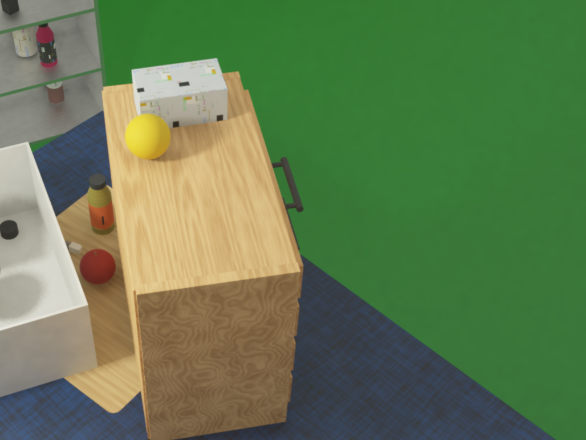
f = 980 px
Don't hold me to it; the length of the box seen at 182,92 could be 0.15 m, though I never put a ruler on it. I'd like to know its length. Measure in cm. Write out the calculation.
Distance ~ 145.9 cm
Endpoints: (134, 101), (227, 88)
Size in pixels = sqrt((227 - 134)**2 + (101 - 88)**2) = 94 px
Actual size = distance * size in pixels / focal length = 145.9 * 94 / 980 = 14.0 cm
